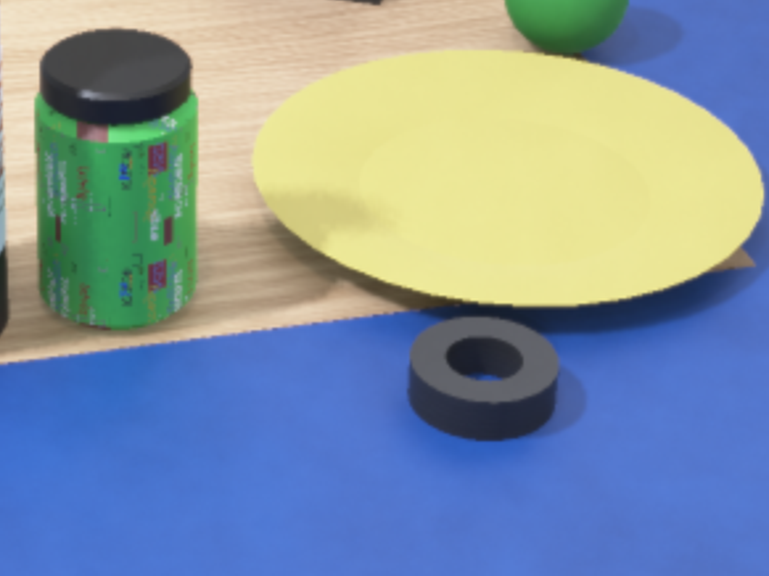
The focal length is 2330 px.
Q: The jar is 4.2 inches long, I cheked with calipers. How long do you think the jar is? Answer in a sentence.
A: It's 4.2 inches long.
